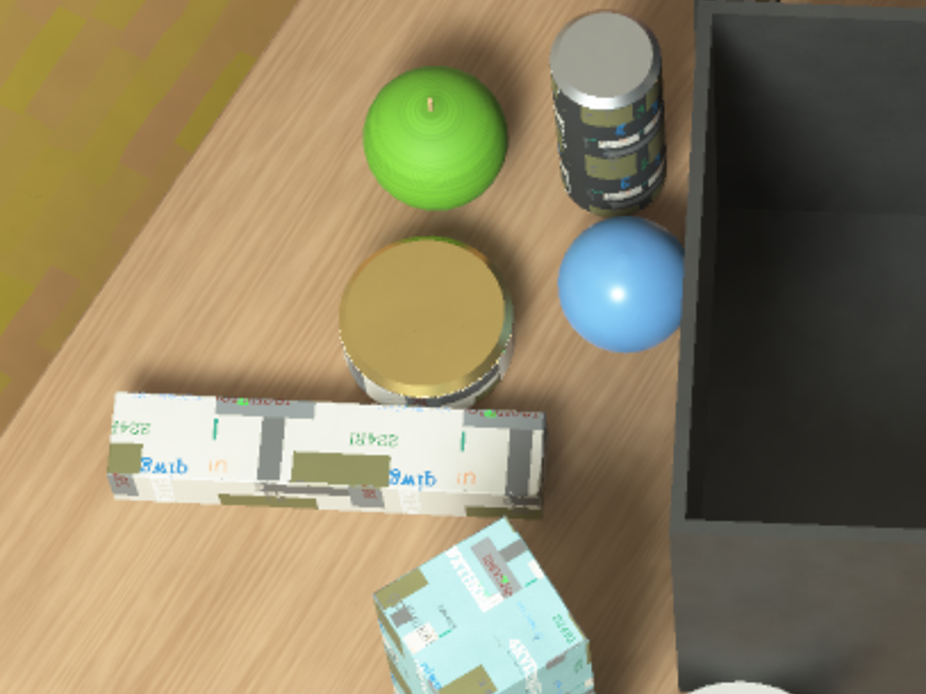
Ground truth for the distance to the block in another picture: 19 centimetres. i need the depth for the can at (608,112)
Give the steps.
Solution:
Real size ≈ 5.1 cm
Opposite edges: (556, 116), (662, 110)
Size in the image = √((662 − 556)² + (116 − 110)²) = 106 px
Focal length ≈ 4930 px
Distance = focal length × real size ÷ size in the image = 4930 × 5.1 ÷ 106 = 237.2 cm
